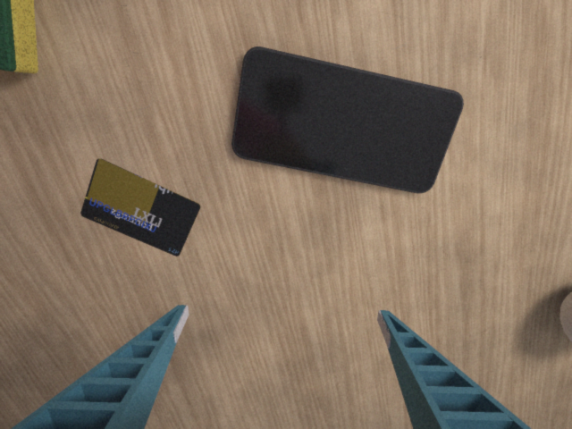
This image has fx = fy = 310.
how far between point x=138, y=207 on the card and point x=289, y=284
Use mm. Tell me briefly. Approximately 144 mm.
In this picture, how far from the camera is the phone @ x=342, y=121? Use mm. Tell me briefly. 224 mm or so.
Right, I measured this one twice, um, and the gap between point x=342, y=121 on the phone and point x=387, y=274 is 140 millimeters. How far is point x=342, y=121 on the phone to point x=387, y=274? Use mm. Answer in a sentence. No need to estimate: it's 140 mm.
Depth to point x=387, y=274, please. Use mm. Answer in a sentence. That's 274 mm.
